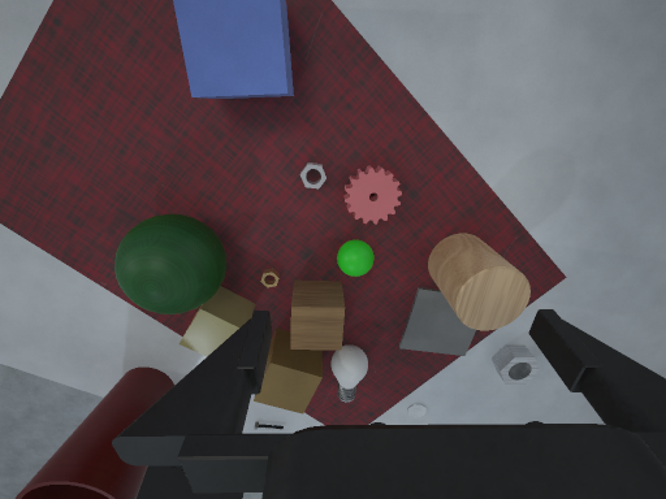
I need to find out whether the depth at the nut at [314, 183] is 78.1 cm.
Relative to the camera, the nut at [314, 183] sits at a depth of 23 cm.
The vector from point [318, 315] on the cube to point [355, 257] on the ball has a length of 4.9 cm.
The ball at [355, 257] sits 23.3 cm from the camera.
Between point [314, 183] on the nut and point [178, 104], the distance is 10 cm.
